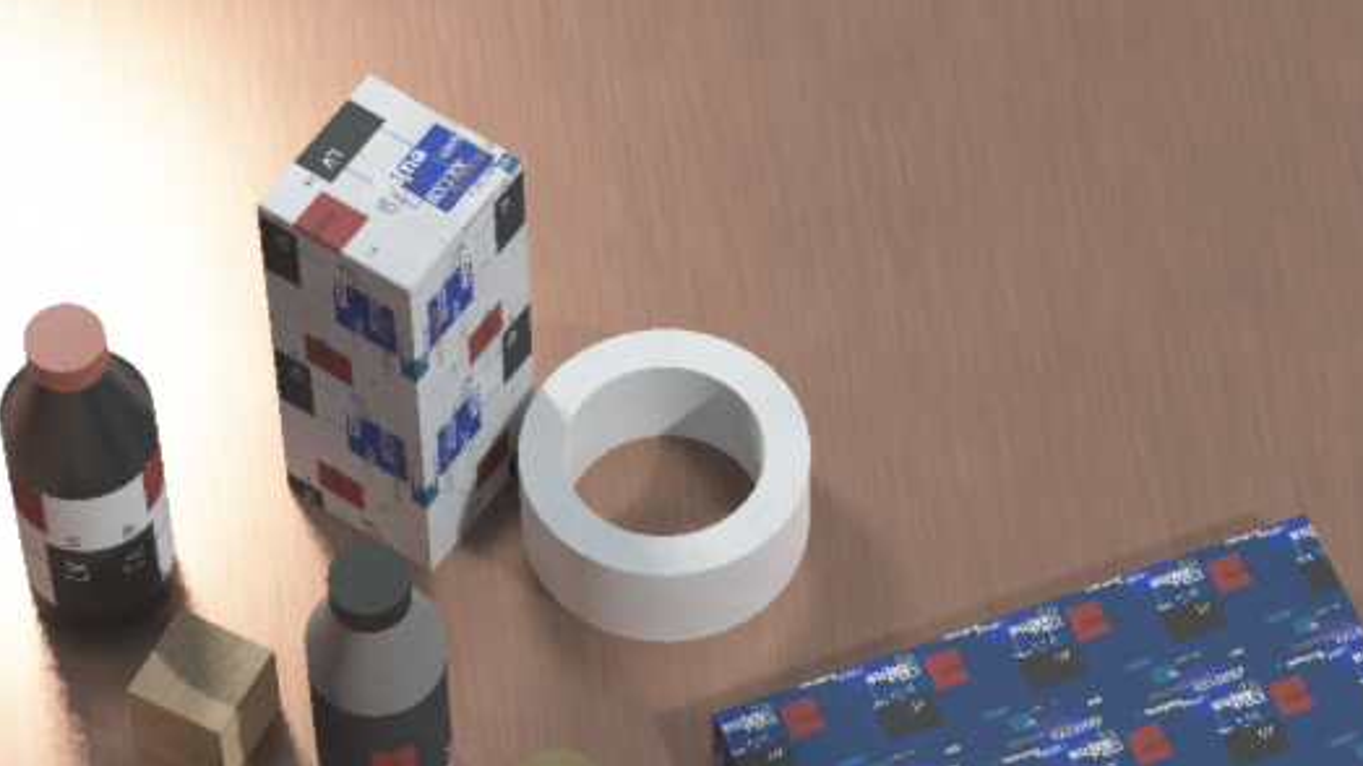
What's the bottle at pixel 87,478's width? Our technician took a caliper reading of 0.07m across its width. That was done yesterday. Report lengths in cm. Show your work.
Real size = 7.0 cm, as given
No estimate is needed, so the answer is 7.0 cm.
